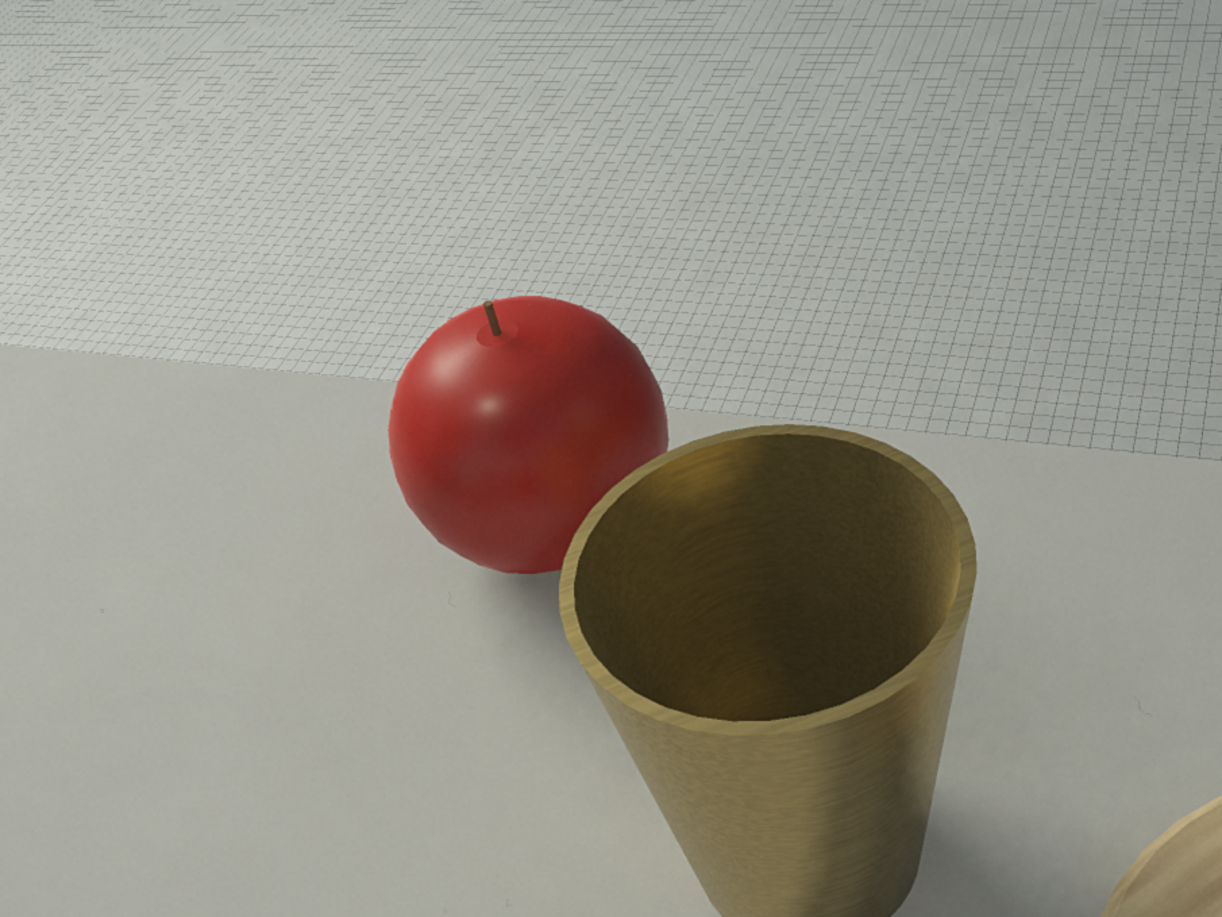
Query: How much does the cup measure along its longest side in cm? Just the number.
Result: 11
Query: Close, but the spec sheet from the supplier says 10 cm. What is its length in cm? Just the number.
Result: 10
